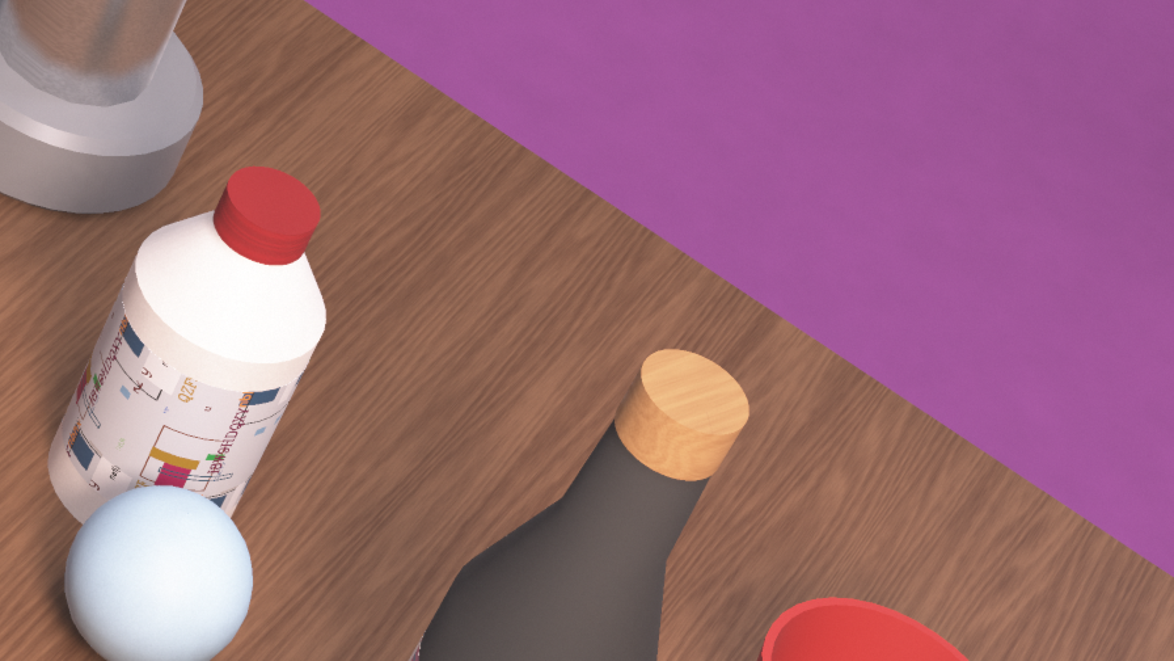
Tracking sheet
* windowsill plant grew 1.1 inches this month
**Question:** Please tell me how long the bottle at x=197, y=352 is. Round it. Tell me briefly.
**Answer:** Around 4 inches, longest side.

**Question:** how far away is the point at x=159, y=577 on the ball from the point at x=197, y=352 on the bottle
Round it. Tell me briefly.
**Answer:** About 3 inches apart.

